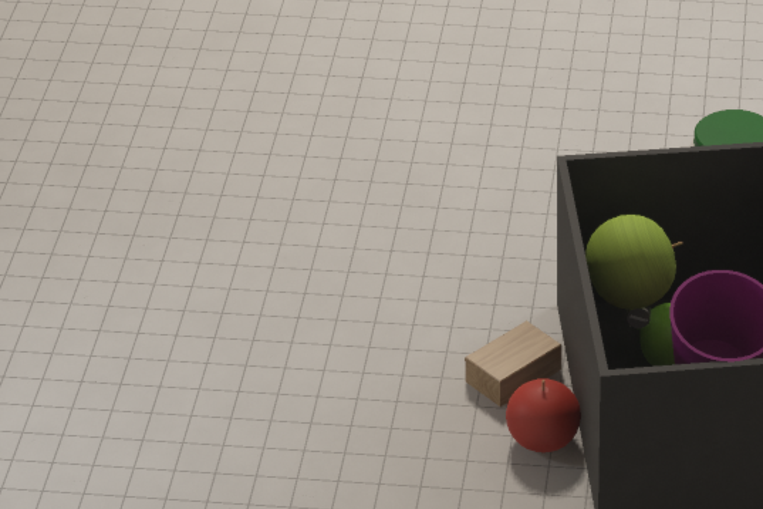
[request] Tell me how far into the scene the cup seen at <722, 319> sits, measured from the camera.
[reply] 2.13 meters.
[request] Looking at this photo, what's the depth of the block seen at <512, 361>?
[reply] 2.25 meters.
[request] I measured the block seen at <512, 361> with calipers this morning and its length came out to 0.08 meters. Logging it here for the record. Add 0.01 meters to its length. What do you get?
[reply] 0.09 meters.
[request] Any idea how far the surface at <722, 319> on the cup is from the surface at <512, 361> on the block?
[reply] 0.21 meters.
